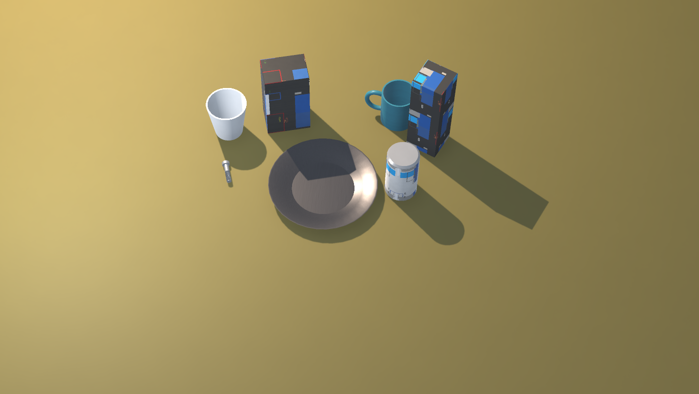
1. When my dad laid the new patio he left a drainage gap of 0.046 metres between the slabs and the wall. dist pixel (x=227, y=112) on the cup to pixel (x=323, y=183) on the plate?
approx. 0.3 metres
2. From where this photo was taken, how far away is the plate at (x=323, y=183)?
approx. 2.6 metres
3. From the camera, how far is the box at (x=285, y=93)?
approx. 2.5 metres
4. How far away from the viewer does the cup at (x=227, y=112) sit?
approx. 2.6 metres
